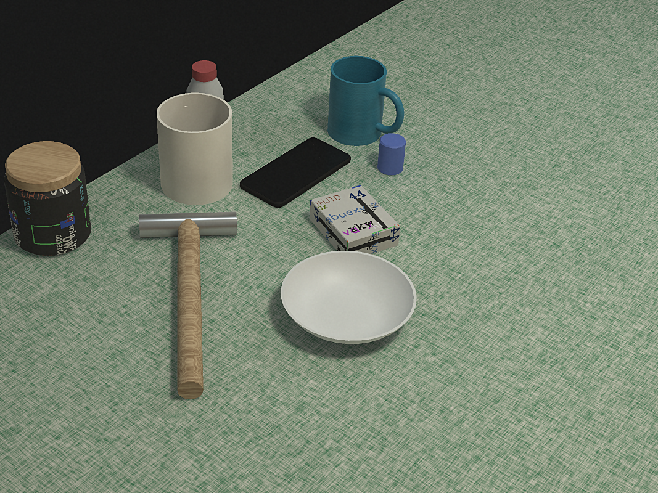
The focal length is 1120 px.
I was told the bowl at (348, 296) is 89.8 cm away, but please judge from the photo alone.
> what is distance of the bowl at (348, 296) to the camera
121.4 cm
